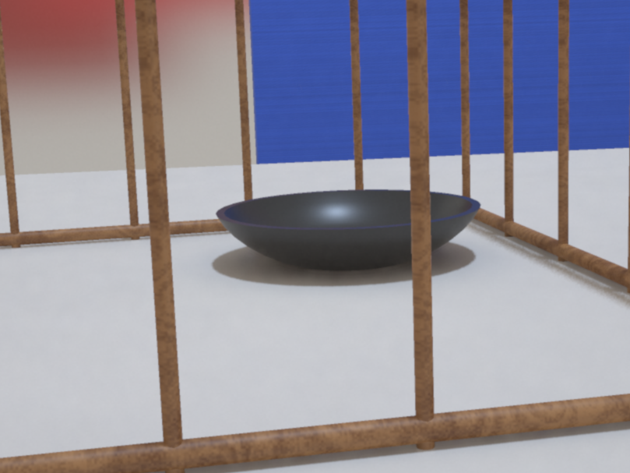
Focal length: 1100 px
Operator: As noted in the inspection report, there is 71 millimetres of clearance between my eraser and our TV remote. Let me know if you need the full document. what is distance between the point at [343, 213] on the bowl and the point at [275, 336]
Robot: 145 millimetres
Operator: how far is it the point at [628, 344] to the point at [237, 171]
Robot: 442 millimetres
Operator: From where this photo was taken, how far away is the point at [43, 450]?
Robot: 218 millimetres
